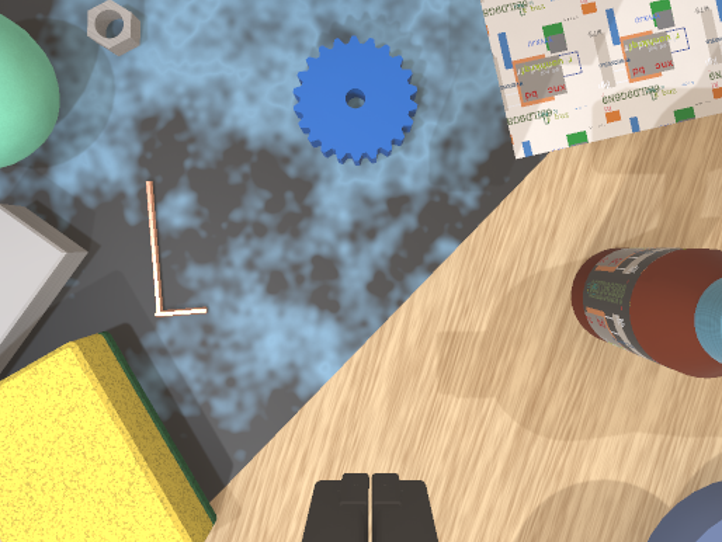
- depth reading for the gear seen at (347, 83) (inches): 9.4
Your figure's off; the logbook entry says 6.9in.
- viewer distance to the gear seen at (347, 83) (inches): 6.9
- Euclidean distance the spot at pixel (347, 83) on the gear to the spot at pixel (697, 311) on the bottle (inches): 4.7
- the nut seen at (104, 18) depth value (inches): 7.2
